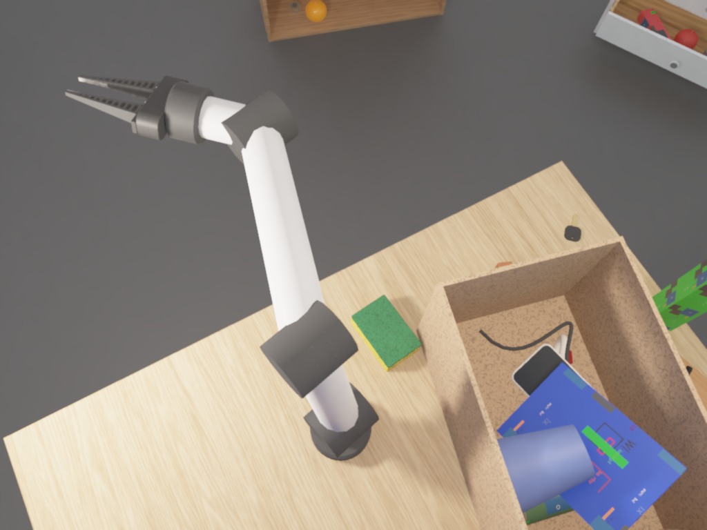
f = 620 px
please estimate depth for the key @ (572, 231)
approx. 106 centimetres
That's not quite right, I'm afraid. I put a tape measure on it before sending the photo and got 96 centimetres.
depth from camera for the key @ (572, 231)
96 centimetres
